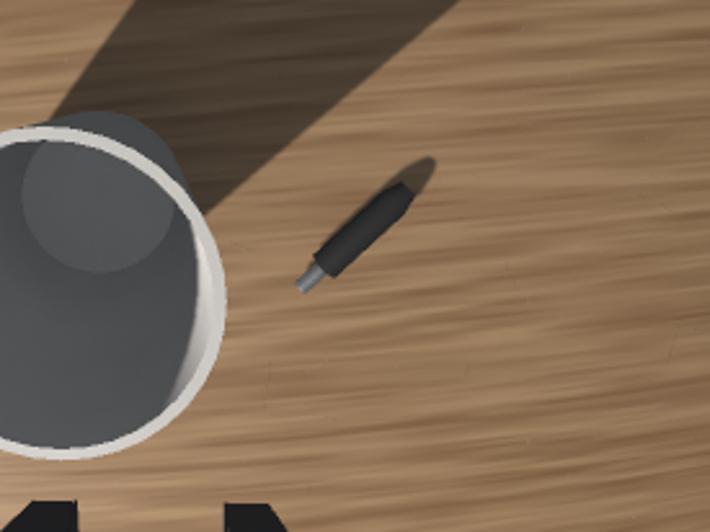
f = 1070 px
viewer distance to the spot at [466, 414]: 387 millimeters
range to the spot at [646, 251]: 379 millimeters
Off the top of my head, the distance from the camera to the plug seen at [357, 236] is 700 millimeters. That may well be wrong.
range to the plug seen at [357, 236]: 351 millimeters
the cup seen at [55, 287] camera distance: 329 millimeters
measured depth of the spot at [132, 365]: 283 millimeters
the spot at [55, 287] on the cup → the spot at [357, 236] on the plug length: 100 millimeters
